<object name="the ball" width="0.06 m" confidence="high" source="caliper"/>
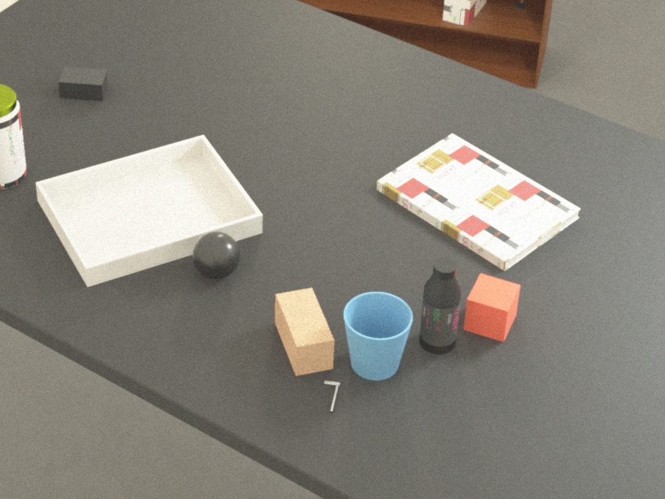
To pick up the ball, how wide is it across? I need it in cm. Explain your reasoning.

True size ≈ 6.0 cm, as given
No estimate is needed, so the answer is 6.0 cm.
